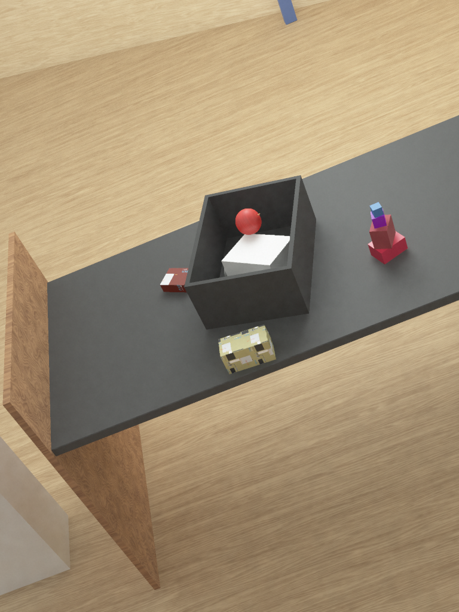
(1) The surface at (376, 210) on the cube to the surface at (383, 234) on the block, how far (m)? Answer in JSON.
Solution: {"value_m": 0.07}
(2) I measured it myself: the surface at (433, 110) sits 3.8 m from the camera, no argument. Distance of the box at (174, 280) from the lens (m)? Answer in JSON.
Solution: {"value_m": 2.35}
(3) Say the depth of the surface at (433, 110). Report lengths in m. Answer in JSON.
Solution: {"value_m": 3.8}
